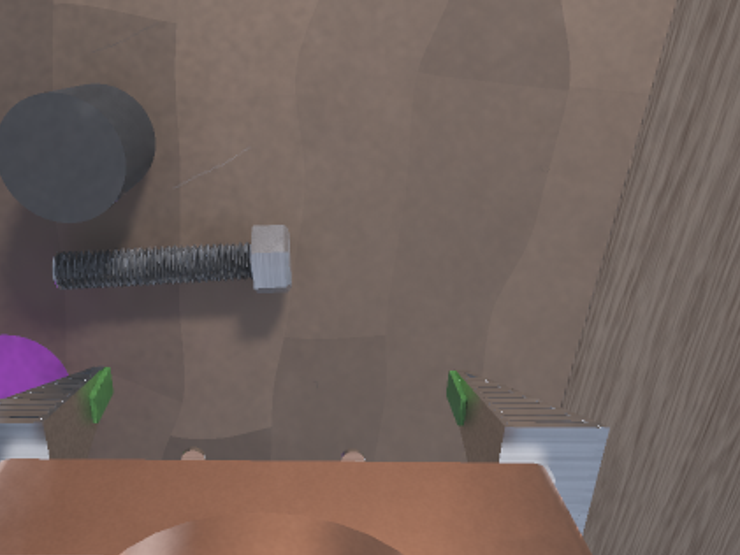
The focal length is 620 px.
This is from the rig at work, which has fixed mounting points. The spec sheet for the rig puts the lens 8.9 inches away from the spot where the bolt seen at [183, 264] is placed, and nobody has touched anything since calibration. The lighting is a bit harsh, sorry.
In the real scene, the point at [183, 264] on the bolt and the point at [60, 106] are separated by 2.8 inches, point to point.
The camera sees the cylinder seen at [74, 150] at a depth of 7.2 inches.
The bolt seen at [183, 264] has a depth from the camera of 8.9 inches.
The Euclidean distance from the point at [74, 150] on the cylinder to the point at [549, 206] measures 6.9 inches.
